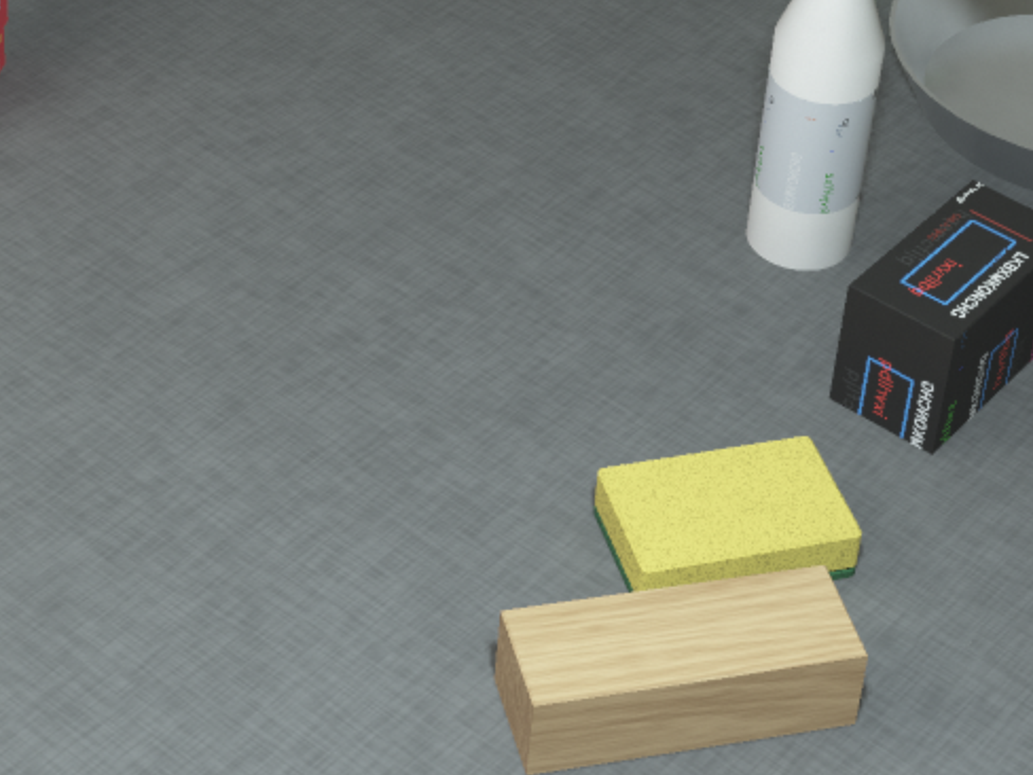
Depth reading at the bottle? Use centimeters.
about 160 cm
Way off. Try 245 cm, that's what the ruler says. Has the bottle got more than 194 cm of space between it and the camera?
yes
